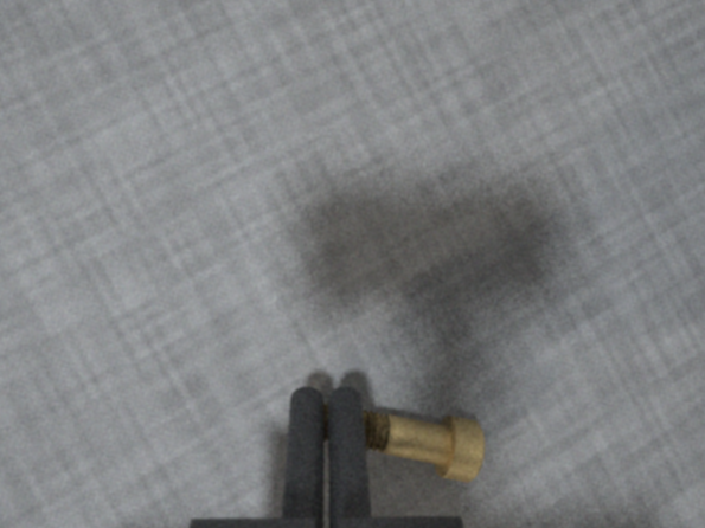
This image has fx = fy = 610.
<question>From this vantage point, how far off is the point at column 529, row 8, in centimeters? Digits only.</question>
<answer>14</answer>
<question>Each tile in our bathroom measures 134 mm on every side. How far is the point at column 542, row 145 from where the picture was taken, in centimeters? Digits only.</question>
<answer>13.9</answer>
